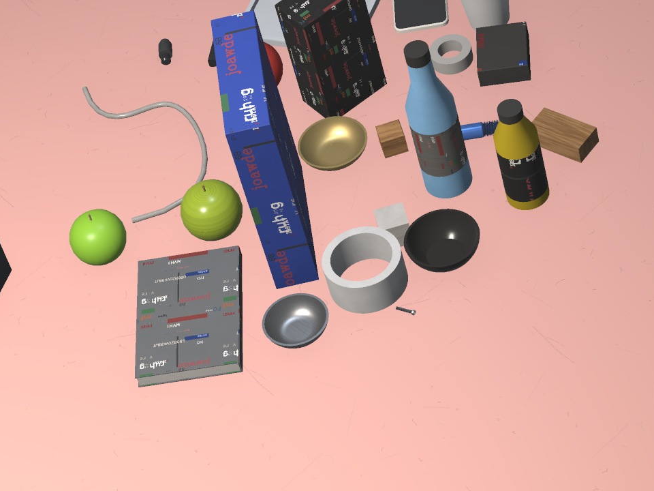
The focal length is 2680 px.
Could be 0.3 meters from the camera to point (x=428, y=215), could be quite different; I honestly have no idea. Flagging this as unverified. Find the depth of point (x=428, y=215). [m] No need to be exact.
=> 3.3
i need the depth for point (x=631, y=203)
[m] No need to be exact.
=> 3.2
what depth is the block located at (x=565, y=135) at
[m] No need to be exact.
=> 3.3
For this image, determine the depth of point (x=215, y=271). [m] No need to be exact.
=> 3.3
